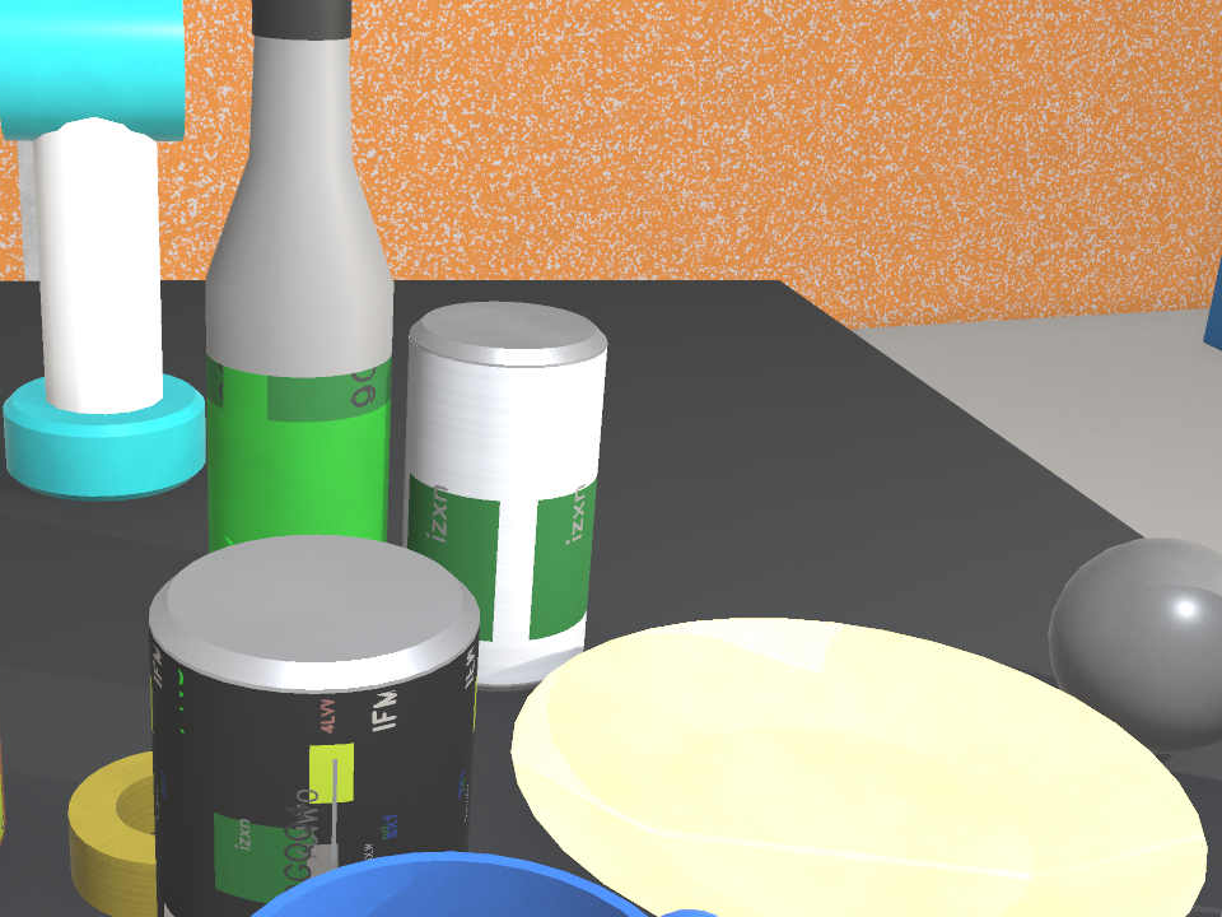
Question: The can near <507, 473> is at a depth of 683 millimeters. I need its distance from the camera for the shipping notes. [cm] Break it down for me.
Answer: Distance ≈ 68.3 cm (from the question)
So the depth is 68.3 cm.
